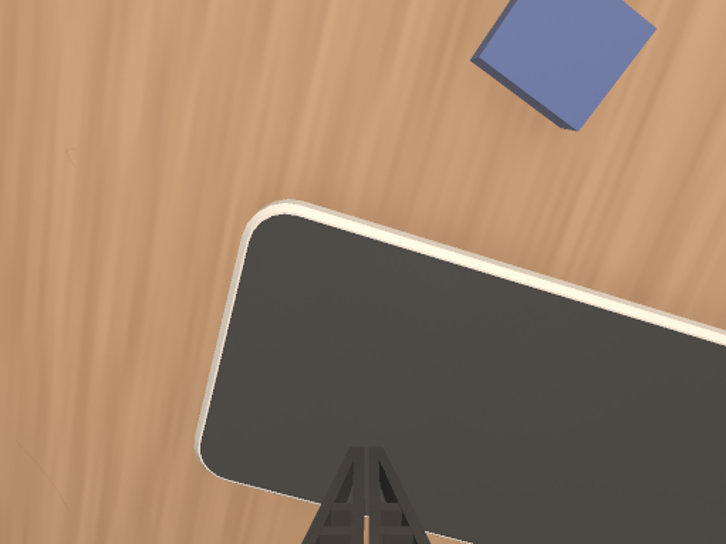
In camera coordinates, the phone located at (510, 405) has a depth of 133 mm.
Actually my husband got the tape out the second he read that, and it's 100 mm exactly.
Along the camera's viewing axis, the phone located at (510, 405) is 100 mm out.
